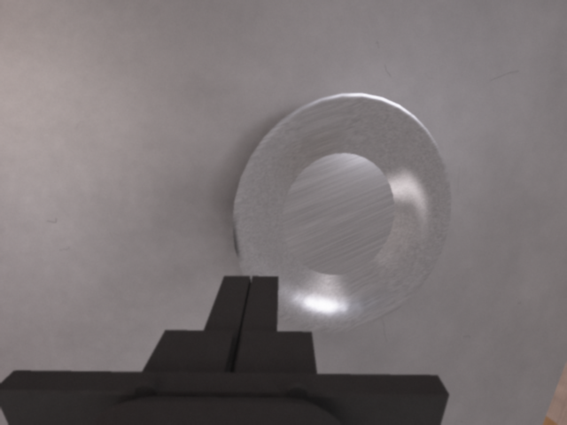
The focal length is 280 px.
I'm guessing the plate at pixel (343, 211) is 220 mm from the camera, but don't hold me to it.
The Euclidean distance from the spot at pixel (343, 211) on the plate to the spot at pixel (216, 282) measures 92 mm.
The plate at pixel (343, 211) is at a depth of 180 mm.
